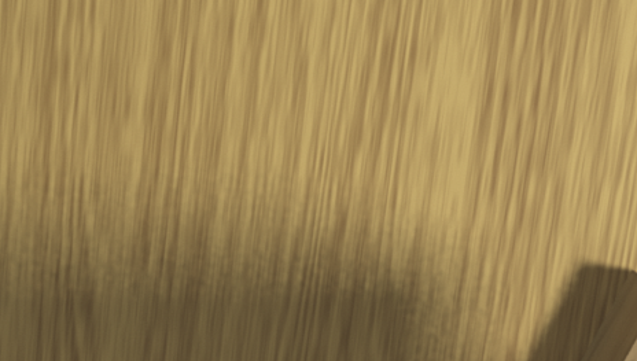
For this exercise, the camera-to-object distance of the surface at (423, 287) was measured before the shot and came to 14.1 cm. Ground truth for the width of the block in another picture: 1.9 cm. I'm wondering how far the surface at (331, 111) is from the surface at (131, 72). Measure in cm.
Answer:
3.5cm
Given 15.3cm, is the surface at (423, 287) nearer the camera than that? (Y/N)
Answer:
Y
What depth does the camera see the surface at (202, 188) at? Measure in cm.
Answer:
14.2cm
